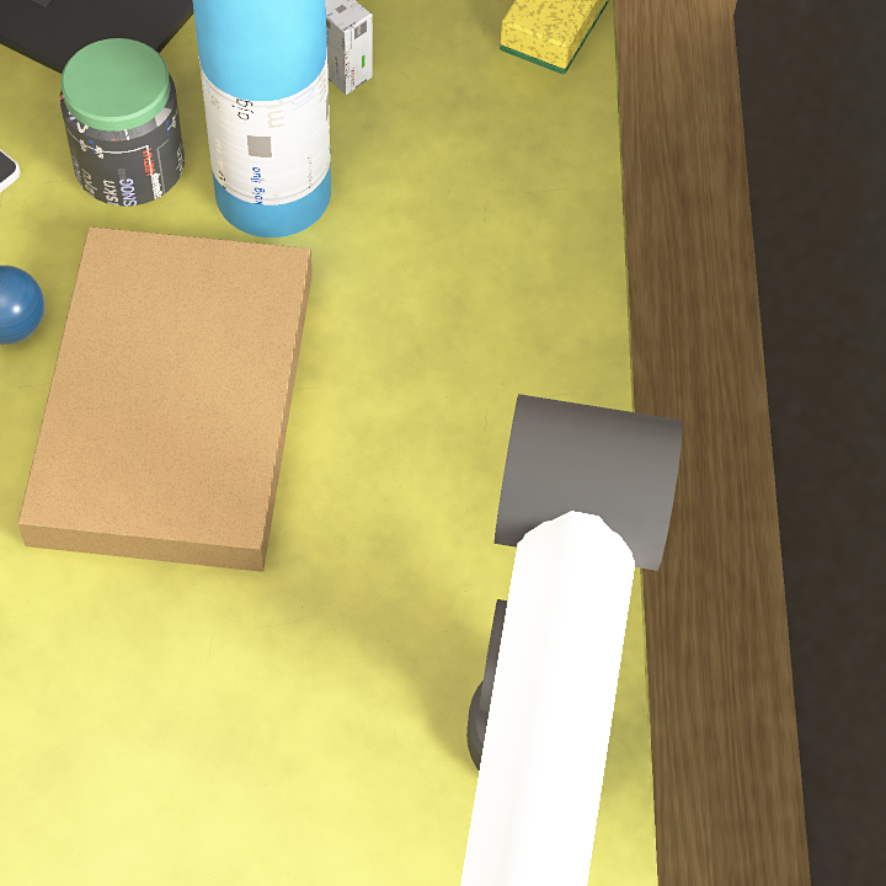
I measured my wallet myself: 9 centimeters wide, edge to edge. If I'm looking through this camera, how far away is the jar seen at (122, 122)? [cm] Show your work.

Physical size ≈ 8.1 cm
Endpoints: (65, 130), (177, 114)
Size in the image = √((177 − 65)² + (130 − 114)²) = 113 px
Focal length ≈ 1940 px
Distance from the camera = focal length × physical size ÷ size in the image = 1940 × 8.1 ÷ 113 = 139.1 cm
